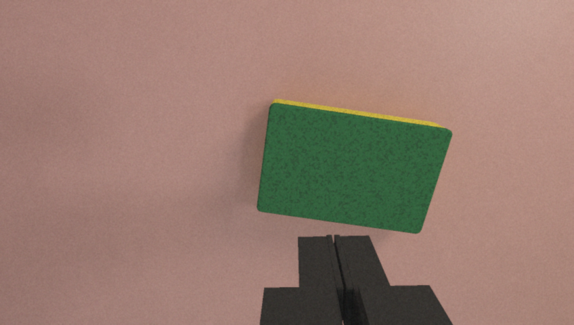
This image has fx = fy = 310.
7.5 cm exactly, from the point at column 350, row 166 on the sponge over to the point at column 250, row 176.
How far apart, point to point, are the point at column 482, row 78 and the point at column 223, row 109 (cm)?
A straight line from the point at column 482, row 78 to the point at column 223, row 109 would be 17.3 cm long.
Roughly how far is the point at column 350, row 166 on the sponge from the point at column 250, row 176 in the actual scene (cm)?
Between the point at column 350, row 166 on the sponge and the point at column 250, row 176, the distance is 7.5 cm.
